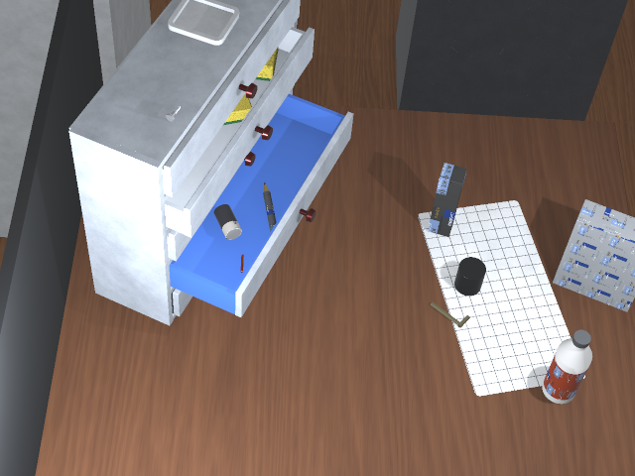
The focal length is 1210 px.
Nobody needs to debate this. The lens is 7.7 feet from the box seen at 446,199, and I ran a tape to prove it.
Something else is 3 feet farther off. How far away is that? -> 10.7 feet
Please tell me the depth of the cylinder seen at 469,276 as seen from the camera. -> approx. 7.6 feet
